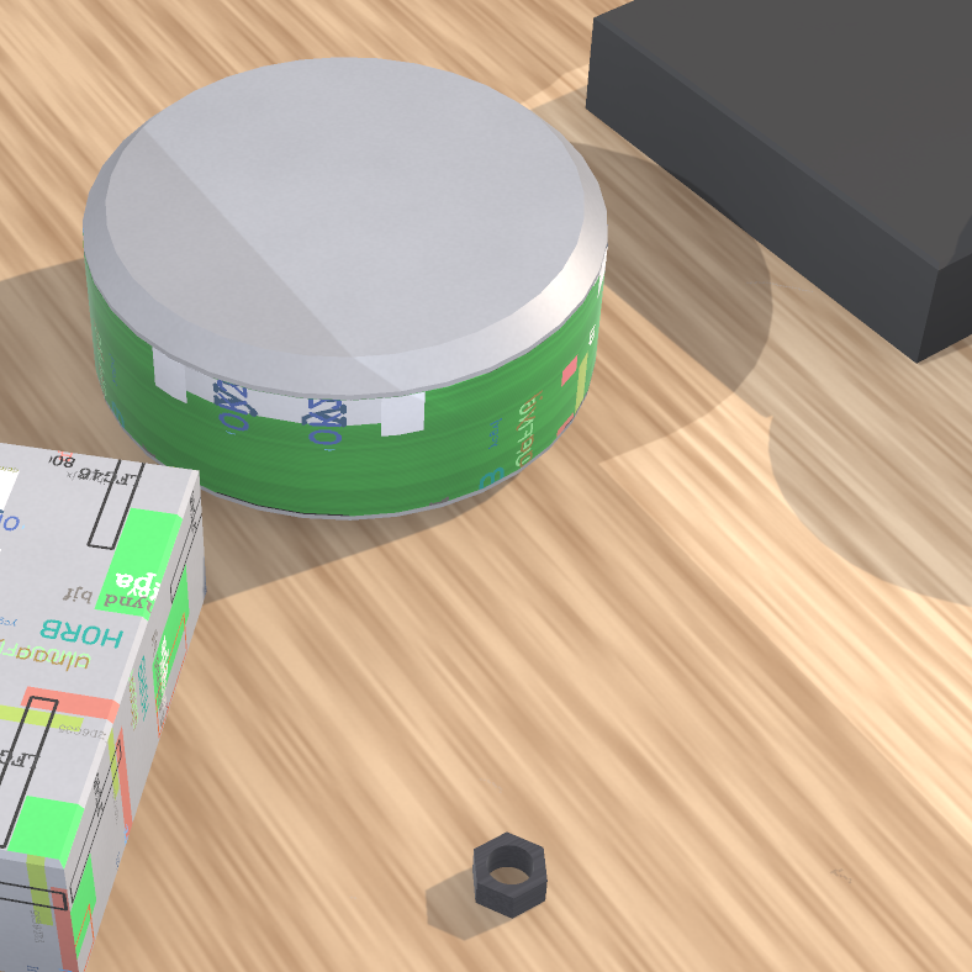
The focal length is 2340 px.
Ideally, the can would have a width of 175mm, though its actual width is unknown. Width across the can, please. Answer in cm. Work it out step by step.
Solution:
Depth ≈ 36.9 cm
Opposite edges: (88, 306), (603, 270)
Span in pixels = √((603 − 88)² + (306 − 270)²) = 516 px
Physical span = depth × span in pixels ÷ focal length = 36.9 × 516 ÷ 2340 = 8.1 cm
